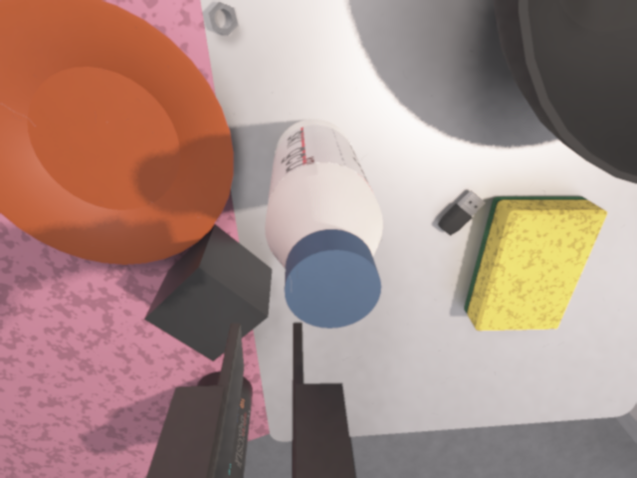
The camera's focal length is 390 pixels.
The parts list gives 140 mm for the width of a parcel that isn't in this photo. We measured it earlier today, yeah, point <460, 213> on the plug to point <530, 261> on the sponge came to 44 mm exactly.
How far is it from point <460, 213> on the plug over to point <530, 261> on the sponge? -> 44 mm
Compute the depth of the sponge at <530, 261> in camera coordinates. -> 196 mm
